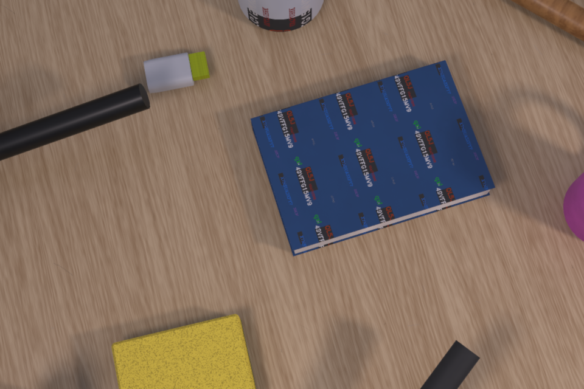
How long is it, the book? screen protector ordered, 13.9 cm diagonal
roughly 17.8 cm
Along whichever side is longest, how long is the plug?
roughly 5.4 cm
